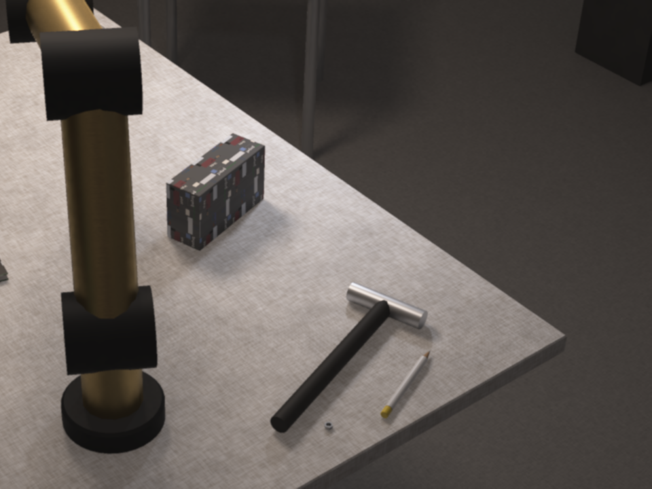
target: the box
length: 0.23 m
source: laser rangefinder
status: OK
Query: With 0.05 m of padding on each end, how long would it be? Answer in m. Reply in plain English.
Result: That would be 0.33 m.
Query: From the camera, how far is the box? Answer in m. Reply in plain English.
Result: The distance between the lens and the box is 2.48 m.
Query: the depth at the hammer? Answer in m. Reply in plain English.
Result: Measured from the camera, the hammer is 2.26 m away.
